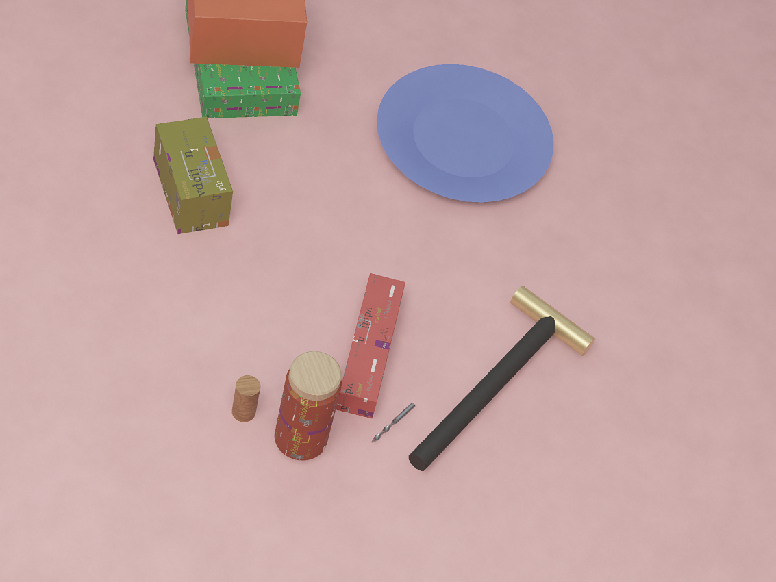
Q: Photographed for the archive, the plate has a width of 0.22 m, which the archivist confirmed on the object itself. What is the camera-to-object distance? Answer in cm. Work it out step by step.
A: Physical span ≈ 22.0 cm (given)
Opposite edges: (380, 104), (550, 161)
Span in pixels = sqrt((550 - 380)^2 + (161 - 104)^2) = 179 px
Focal length ≈ 1650 px
Distance from the camera = focal length * physical span / span in pixels = 1650 * 22.0 / 179 = 202.8 cm
